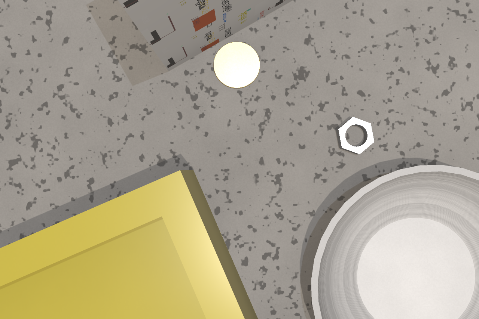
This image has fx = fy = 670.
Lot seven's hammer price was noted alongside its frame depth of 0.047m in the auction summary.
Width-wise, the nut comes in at 0.017m.
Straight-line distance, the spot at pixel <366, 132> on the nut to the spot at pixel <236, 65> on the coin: 0.072m.
